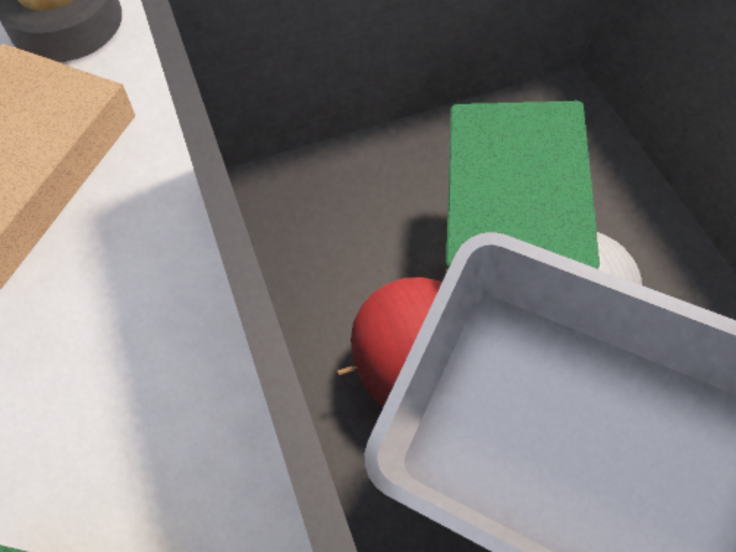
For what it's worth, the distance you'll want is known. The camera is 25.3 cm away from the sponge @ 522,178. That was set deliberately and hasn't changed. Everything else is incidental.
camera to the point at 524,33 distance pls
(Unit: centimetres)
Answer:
33.7 cm
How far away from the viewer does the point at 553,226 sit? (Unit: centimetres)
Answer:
24 cm
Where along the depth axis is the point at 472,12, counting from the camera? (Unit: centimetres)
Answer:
31.2 cm
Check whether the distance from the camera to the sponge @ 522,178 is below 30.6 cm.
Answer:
yes
